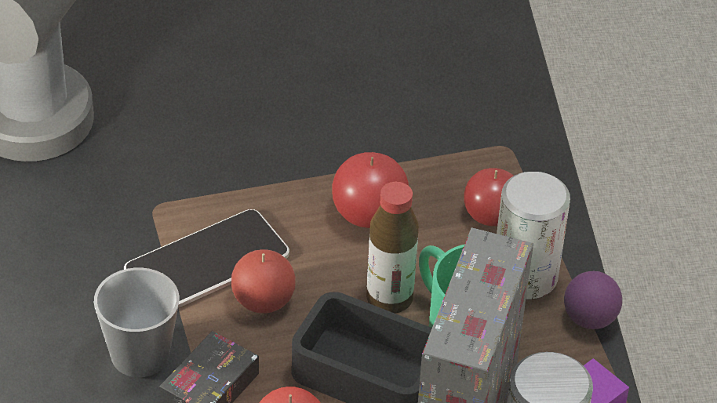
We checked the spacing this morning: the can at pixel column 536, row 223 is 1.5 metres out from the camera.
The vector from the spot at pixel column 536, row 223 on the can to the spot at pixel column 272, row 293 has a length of 0.2 metres.
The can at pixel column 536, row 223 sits 1.5 metres from the camera.
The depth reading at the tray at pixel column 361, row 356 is 1.52 metres.
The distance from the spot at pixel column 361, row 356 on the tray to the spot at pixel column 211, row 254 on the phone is 0.15 metres.
